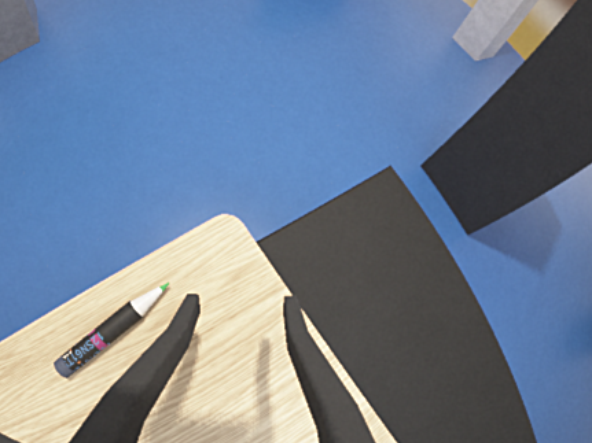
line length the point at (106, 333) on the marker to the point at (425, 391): 0.247 m.
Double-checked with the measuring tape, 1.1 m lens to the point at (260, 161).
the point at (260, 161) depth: 1.1 m.
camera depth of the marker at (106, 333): 0.152 m.
